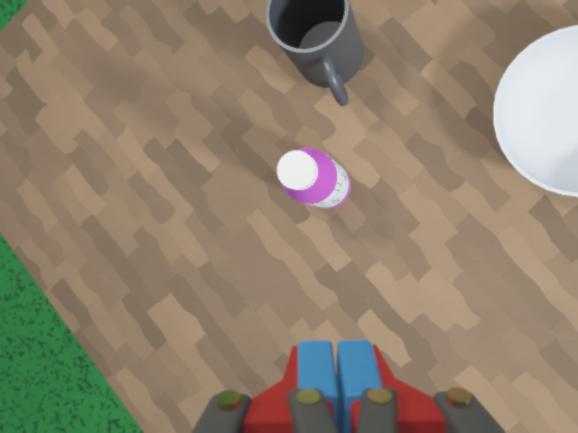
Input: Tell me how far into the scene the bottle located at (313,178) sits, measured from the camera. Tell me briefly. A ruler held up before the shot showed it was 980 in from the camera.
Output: 980 in can't be right. It looks like about 16.2 in.
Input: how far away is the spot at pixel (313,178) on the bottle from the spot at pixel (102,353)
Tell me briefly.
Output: The distance is about 13.9 in.
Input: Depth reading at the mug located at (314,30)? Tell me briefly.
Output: Approximately 21.6 in.
